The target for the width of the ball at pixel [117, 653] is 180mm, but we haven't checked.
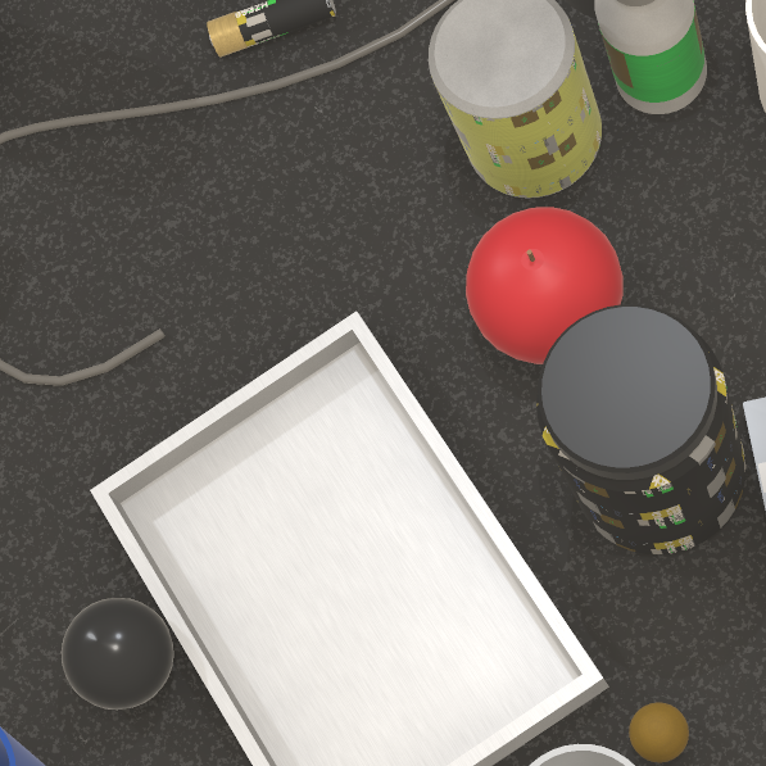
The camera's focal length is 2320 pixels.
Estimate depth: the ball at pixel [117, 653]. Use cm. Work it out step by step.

True span ≈ 5.5 cm
Opposite edges: (62, 653), (172, 653)
Span in pixels = 172 - 62 = 110 px
Depth = focal length × true span / span in pixels = 2320 × 5.5 / 110 = 116.0 cm
